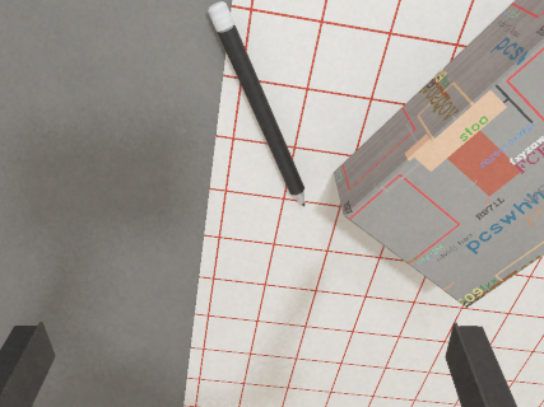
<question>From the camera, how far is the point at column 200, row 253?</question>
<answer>approximately 24.4 centimetres</answer>
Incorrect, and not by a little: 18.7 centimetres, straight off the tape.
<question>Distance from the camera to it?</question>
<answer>18.7 centimetres</answer>
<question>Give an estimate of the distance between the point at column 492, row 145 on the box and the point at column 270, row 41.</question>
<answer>approximately 6.7 centimetres</answer>
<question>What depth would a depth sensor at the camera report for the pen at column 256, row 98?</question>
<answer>approximately 14.8 centimetres</answer>
